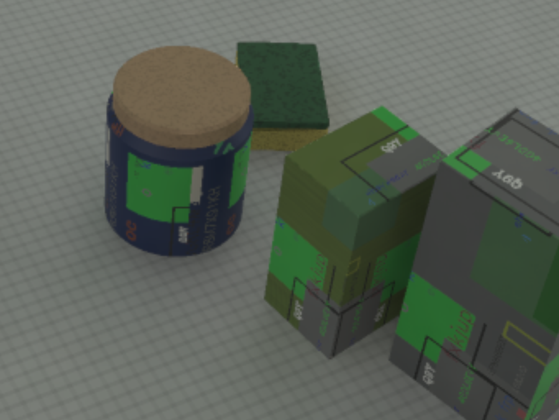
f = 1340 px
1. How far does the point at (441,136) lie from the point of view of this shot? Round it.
38 inches
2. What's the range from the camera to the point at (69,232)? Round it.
33 inches
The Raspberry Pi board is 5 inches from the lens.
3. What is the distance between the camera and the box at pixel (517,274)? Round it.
27 inches
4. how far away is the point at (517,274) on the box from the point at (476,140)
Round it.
3 inches
